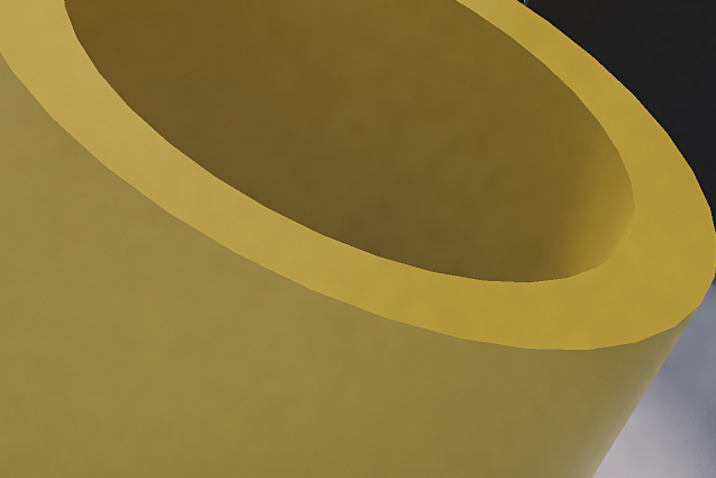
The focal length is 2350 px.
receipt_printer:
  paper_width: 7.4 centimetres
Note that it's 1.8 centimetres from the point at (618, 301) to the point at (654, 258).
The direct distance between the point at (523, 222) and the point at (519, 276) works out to 0.9 centimetres.
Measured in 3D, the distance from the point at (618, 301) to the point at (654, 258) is 1.8 centimetres.
